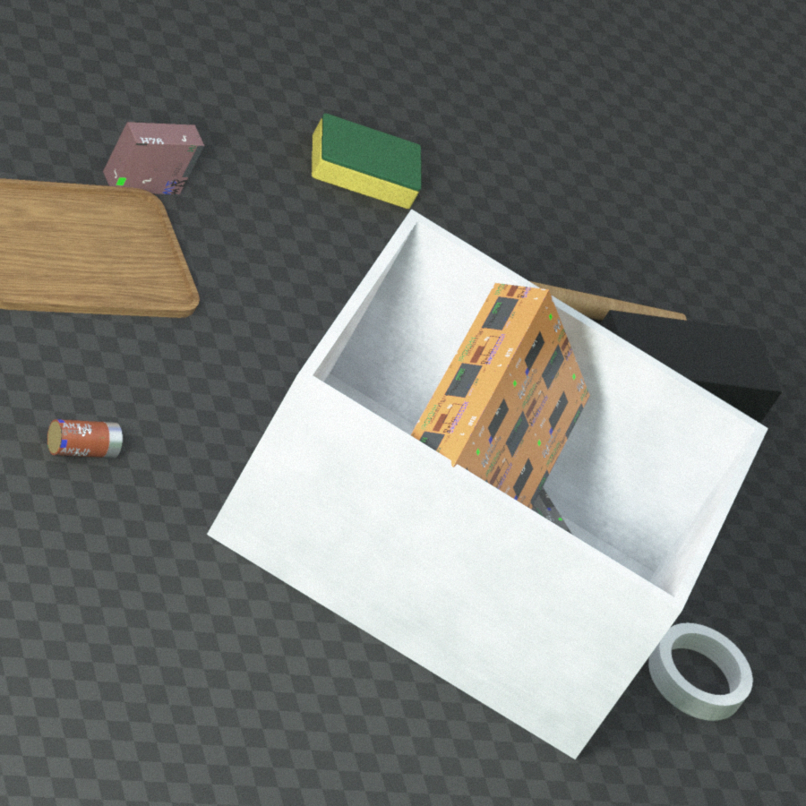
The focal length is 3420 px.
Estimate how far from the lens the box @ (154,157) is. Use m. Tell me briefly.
The depth of the box @ (154,157) is 3.42 m.

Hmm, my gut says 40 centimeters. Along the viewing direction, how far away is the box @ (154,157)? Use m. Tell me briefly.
Relative to the camera, the box @ (154,157) sits at a depth of 3.42 m.

